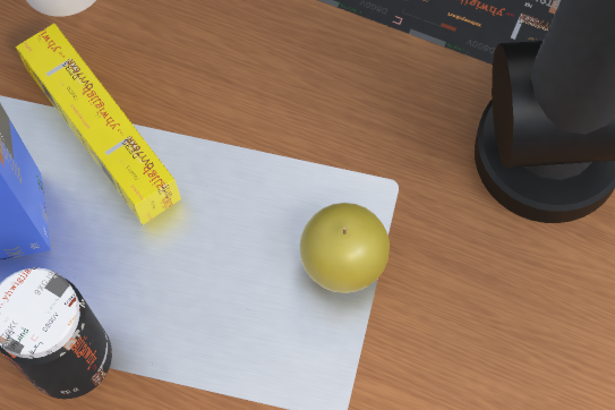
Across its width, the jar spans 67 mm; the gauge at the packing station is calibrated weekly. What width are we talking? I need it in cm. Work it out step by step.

Physical size ≈ 6.7 cm, as given
No estimate is needed, so the answer is 6.7 cm.
